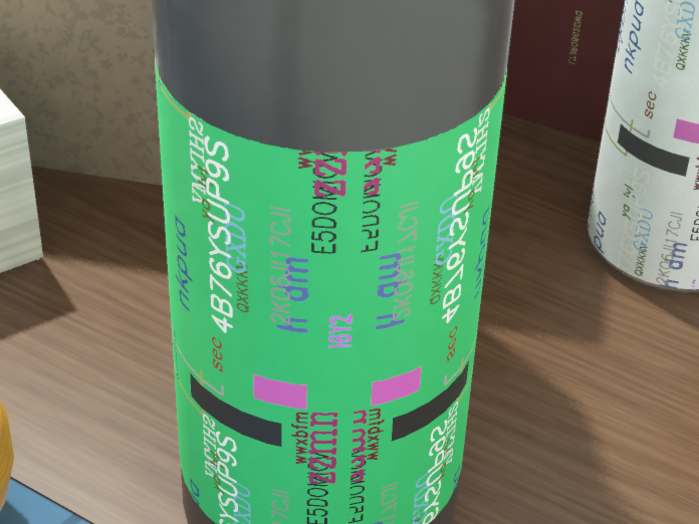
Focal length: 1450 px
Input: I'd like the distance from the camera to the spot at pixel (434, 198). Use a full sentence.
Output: The camera is separated from the spot at pixel (434, 198) by 27.2cm.
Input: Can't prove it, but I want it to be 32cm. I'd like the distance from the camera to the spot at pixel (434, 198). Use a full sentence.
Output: Relative to the camera, the spot at pixel (434, 198) sits at a depth of 27.2cm.
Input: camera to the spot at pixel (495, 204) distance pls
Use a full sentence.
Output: Along the camera's viewing axis, the spot at pixel (495, 204) is 46cm out.
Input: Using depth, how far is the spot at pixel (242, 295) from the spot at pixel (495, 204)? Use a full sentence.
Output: A string stretched from the spot at pixel (242, 295) to the spot at pixel (495, 204) would measure 18.9cm.
